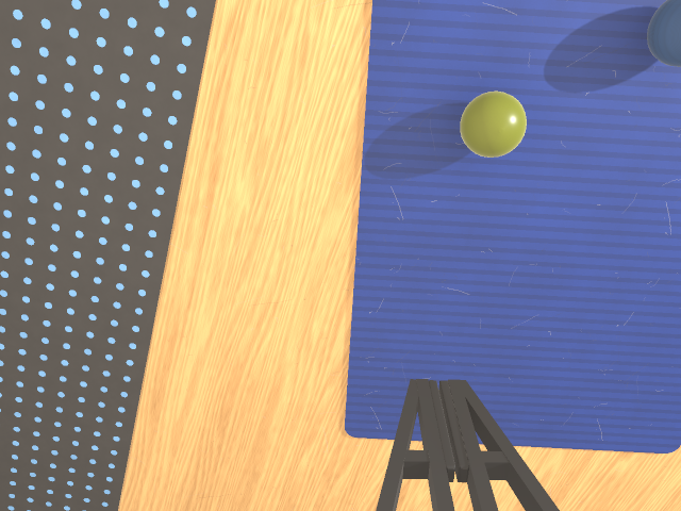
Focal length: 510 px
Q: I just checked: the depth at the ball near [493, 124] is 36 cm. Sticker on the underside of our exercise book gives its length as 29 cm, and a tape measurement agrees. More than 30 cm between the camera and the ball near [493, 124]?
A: yep
